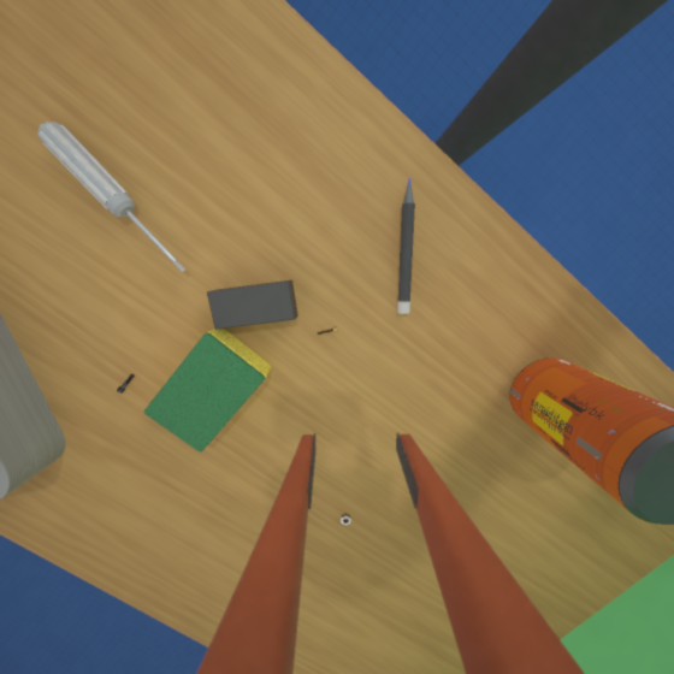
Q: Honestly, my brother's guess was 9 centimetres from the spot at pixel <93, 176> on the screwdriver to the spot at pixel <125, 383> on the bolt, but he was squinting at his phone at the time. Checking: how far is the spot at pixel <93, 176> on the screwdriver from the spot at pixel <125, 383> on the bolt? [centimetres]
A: Just about 17.1 centimeters.
